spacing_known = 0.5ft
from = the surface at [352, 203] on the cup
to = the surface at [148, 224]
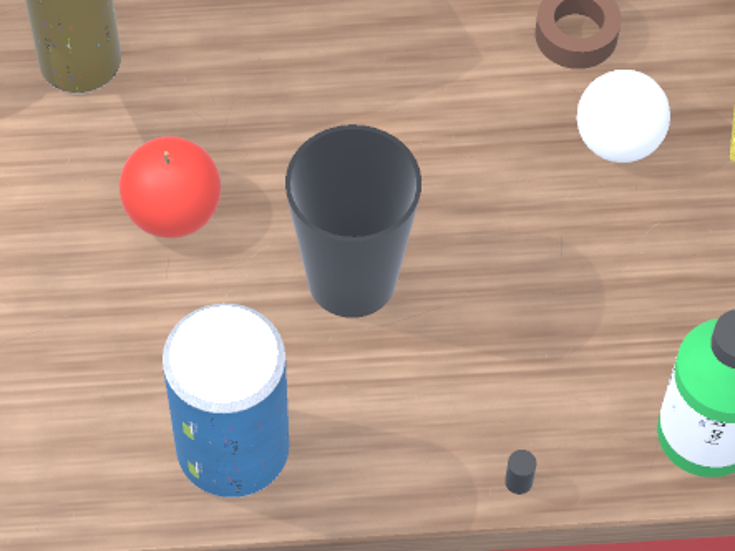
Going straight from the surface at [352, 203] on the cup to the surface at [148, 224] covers 0.5ft.
